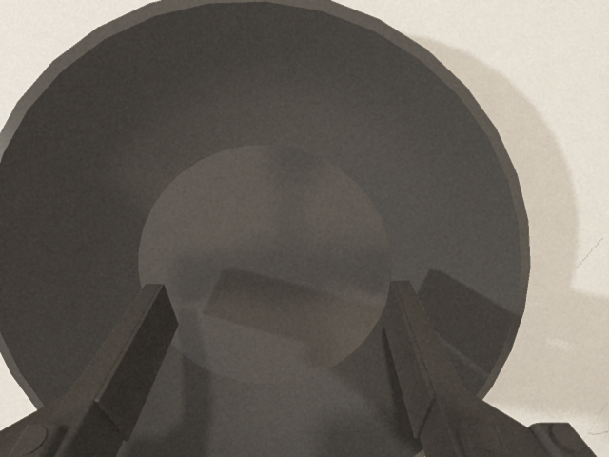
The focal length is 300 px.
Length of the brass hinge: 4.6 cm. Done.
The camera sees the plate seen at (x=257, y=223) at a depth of 10.9 cm.
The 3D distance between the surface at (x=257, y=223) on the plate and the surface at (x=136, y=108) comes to 5.1 cm.
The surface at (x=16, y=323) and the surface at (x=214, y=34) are 10.6 cm apart.
